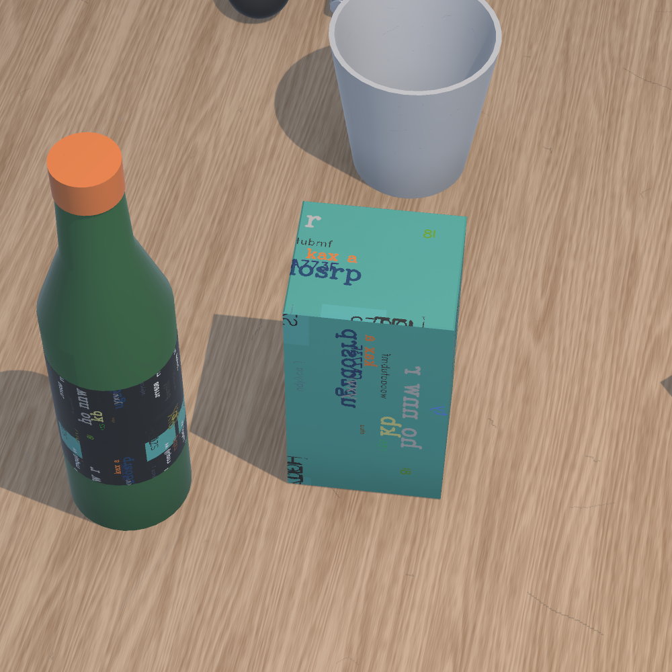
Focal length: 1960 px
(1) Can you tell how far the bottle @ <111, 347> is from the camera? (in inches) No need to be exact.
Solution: 33 inches
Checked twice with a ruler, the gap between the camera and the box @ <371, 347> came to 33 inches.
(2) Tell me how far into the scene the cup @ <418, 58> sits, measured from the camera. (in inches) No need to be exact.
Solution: 41 inches
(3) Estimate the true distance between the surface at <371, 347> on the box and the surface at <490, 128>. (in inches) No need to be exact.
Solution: 11 inches
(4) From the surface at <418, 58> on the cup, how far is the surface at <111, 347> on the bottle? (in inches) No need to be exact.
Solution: 12 inches
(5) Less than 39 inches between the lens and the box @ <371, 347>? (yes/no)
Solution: Yes
